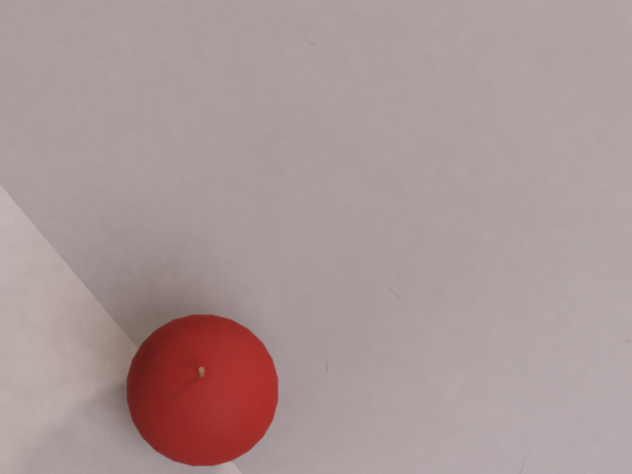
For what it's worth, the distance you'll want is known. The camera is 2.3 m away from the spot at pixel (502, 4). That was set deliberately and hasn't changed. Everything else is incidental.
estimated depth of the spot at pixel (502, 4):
2.3 m
